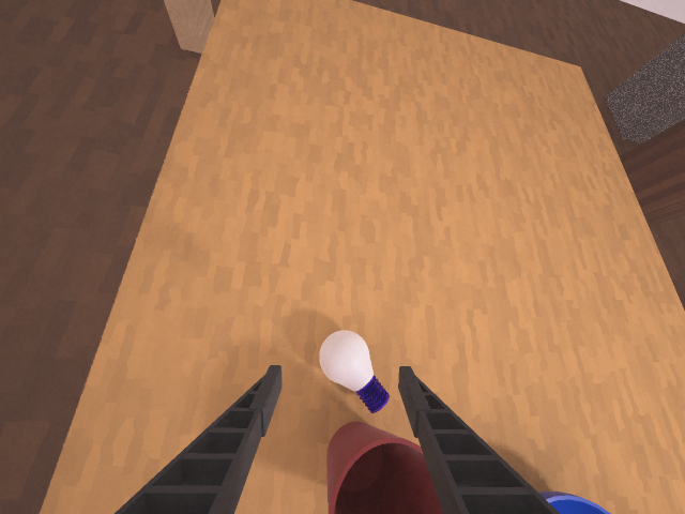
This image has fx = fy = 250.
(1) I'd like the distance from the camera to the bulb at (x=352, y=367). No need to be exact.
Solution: approx. 24cm
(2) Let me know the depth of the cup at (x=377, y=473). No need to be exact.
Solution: approx. 25cm
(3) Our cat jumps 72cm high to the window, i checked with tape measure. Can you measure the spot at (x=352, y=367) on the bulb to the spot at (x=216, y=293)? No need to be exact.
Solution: approx. 17cm
